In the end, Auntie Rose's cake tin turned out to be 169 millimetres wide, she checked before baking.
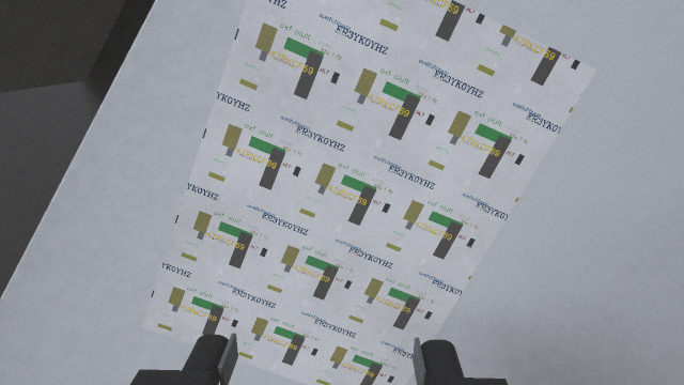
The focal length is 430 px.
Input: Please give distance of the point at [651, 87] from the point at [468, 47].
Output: Approximately 117 millimetres
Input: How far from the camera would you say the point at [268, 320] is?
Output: Approximately 323 millimetres
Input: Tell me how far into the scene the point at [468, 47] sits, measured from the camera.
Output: Approximately 257 millimetres
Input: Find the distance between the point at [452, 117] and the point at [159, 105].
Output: Approximately 187 millimetres
